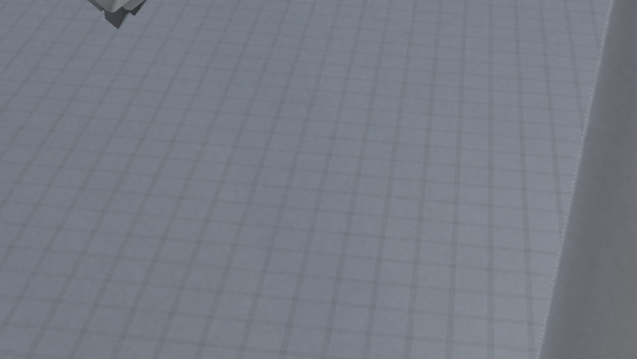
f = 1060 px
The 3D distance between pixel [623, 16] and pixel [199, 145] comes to 0.789 m.
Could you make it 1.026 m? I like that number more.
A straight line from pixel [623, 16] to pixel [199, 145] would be 0.789 m long.
